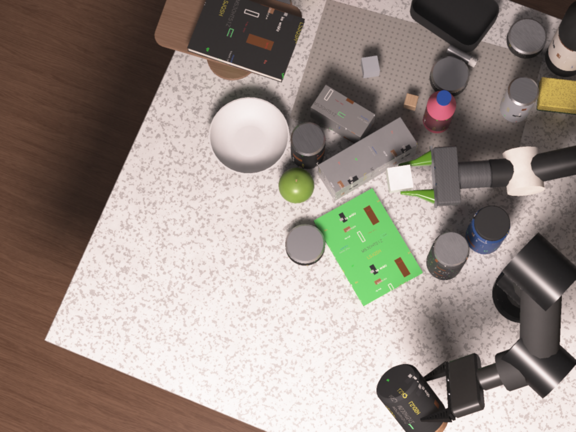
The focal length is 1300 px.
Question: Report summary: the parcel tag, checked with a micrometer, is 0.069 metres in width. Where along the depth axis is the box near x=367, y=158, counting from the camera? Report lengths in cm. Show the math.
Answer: True span ≈ 8.6 cm
Edge pixels: (357, 142), (377, 175)
Apparent span = √((377 - 357)² + (175 - 142)²) = 39 px
Distance from the camera = focal length · true span / apparent span = 1300 · 8.6 / 39 = 286.7 cm
